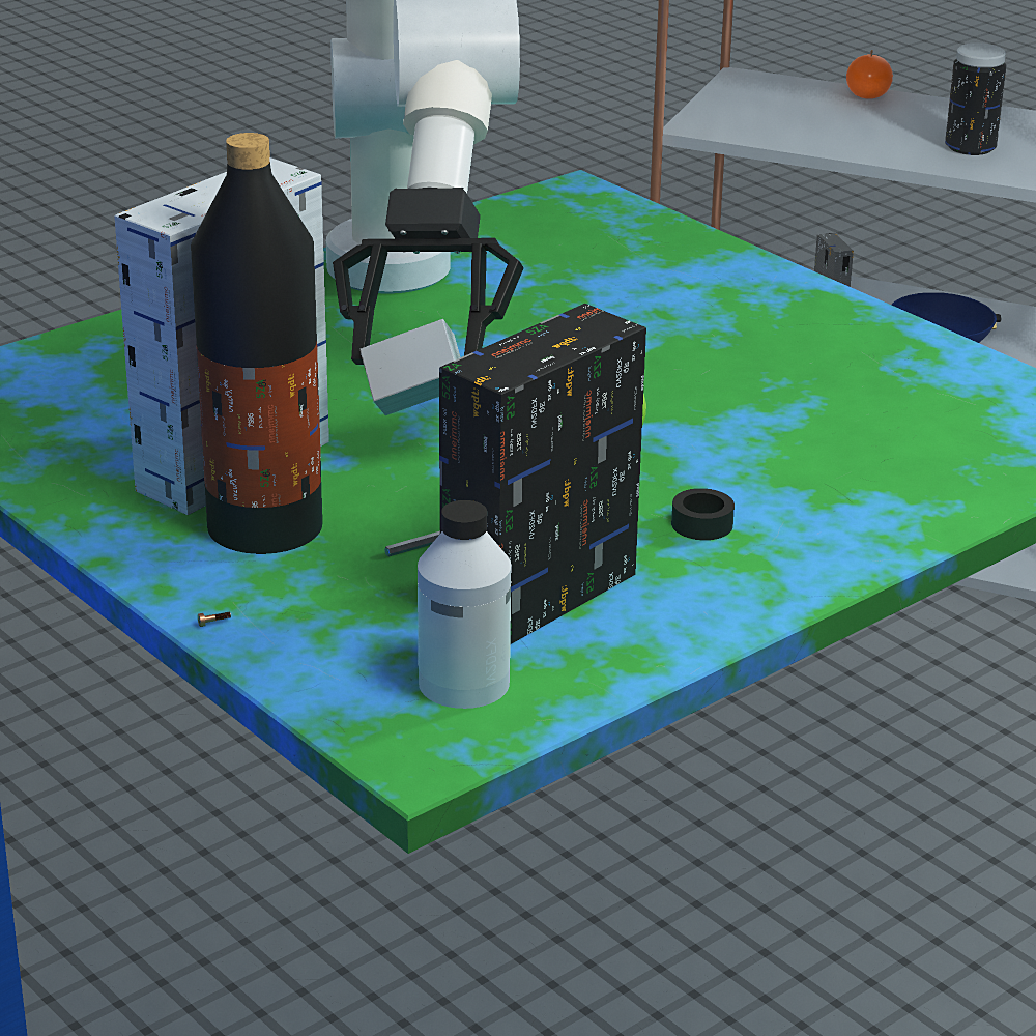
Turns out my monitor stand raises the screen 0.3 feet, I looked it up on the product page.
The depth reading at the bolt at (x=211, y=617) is 5.5 feet.
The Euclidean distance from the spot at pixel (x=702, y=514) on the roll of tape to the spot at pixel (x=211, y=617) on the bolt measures 1.3 feet.
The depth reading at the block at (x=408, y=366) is 6 feet.
